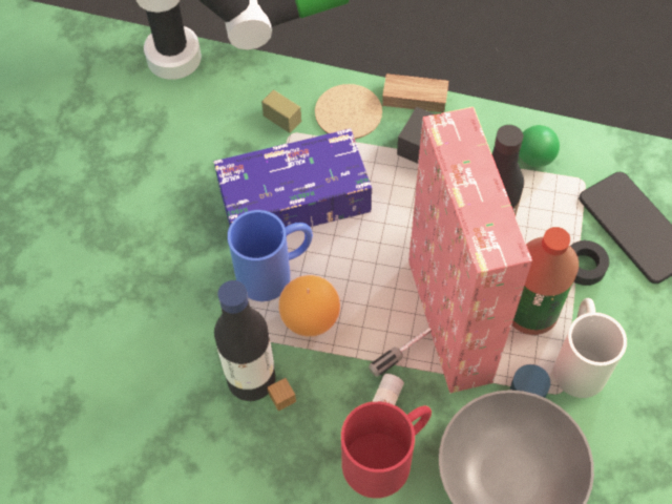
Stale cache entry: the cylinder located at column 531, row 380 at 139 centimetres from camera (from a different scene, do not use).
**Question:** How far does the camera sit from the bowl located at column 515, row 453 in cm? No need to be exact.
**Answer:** ~121 centimetres

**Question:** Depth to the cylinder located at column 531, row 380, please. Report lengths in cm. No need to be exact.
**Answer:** ~122 centimetres

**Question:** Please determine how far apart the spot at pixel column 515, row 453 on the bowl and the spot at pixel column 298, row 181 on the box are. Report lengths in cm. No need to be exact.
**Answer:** ~43 centimetres

